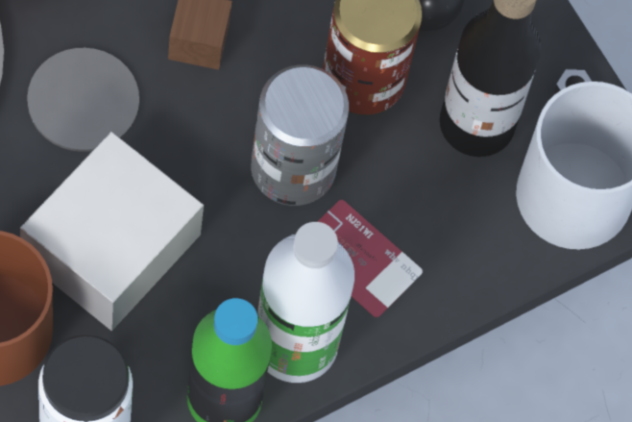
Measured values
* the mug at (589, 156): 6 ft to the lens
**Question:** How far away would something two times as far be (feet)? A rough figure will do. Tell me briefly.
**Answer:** It works out to 12 ft.

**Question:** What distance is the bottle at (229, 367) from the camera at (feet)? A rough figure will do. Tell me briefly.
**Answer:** The camera is separated from the bottle at (229, 367) by 5 ft.

